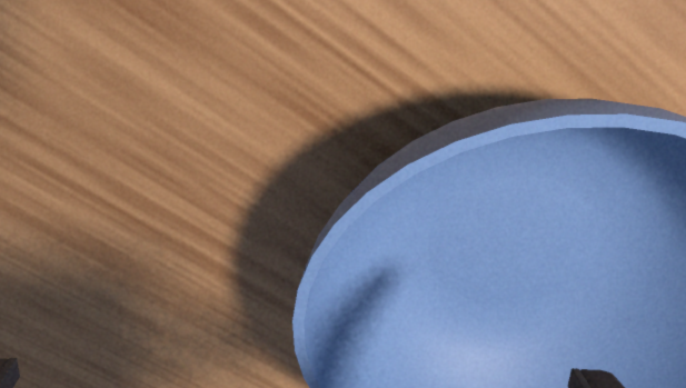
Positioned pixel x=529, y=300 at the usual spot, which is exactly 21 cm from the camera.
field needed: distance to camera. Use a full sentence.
The camera is separated from pixel x=529, y=300 by 21 cm.

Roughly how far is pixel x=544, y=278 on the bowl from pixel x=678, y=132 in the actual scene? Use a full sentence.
A straight line from pixel x=544, y=278 on the bowl to pixel x=678, y=132 would be 8.4 cm long.

